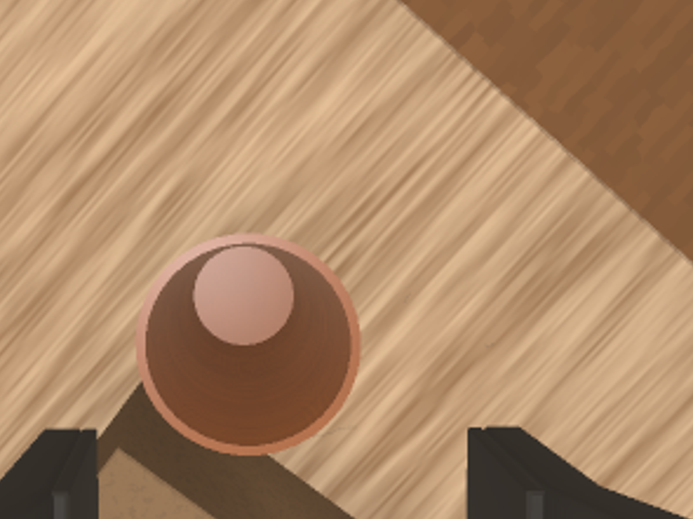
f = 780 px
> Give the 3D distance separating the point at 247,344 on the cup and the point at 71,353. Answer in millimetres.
about 76 mm
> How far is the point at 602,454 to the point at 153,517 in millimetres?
about 207 mm
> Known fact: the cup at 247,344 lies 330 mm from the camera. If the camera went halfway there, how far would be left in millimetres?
165 mm
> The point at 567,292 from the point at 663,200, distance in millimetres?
about 1020 mm
